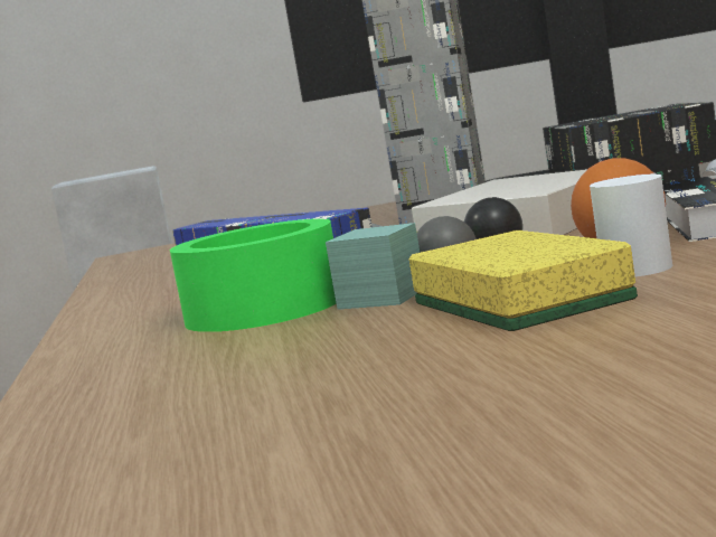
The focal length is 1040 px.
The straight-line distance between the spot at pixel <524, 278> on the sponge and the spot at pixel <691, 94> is 4534mm.
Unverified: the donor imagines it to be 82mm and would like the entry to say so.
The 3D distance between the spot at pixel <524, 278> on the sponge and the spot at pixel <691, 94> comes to 4534mm.
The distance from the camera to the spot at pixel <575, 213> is 635mm.
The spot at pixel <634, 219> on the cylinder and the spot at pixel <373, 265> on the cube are 147mm apart.
